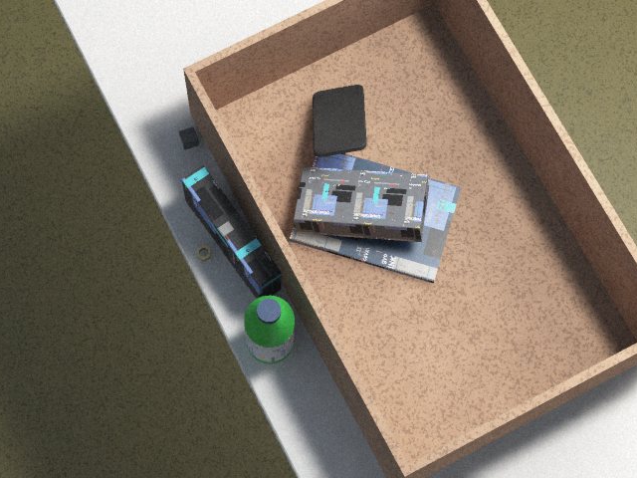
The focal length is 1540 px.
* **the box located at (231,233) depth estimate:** 2.02 metres
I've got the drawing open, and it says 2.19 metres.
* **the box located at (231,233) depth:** 2.19 metres
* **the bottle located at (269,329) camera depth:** 2.1 metres
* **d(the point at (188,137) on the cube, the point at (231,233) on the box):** 0.21 metres
